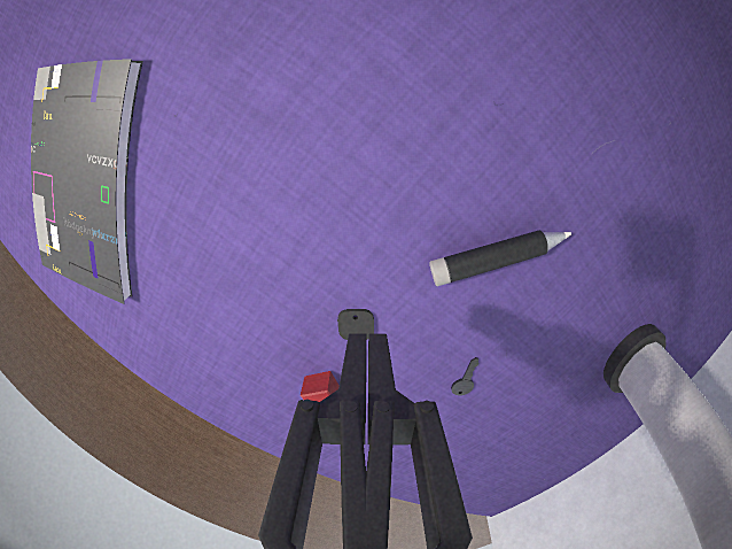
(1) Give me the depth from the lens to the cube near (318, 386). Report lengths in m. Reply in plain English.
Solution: I'd say 0.244 m.
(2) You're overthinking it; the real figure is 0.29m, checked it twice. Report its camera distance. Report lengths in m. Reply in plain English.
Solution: According to the information above, 0.29 m.
